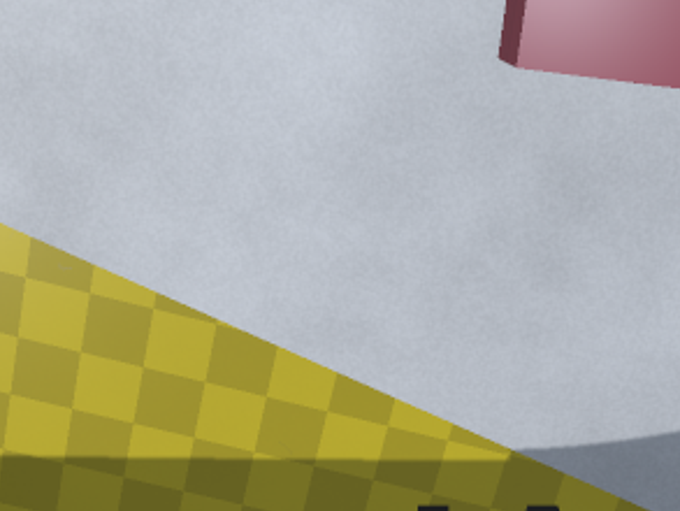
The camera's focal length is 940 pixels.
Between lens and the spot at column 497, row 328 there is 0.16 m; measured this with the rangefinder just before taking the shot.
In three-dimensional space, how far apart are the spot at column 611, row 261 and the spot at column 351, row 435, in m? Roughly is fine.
0.06 m

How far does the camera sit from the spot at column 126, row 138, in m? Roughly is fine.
0.16 m

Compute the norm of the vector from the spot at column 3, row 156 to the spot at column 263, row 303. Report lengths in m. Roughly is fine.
0.05 m

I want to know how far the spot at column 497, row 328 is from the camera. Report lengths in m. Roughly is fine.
0.16 m

